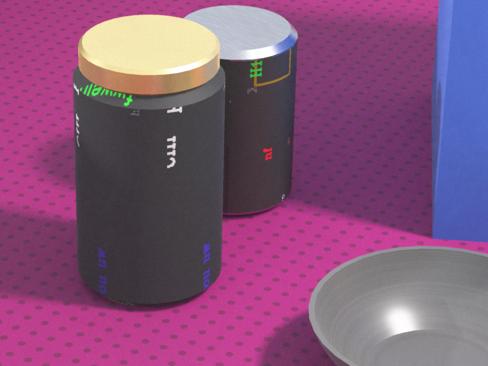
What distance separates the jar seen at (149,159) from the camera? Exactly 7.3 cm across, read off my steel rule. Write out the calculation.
True size = 7.3 cm (from the question)
Opposite edges: (74, 160), (223, 160)
Size in the image = 223 - 74 = 149 px
Focal length ≈ 1740 px
Depth = focal length * true size / size in the image = 1740 * 7.3 / 149 = 85.2 cm
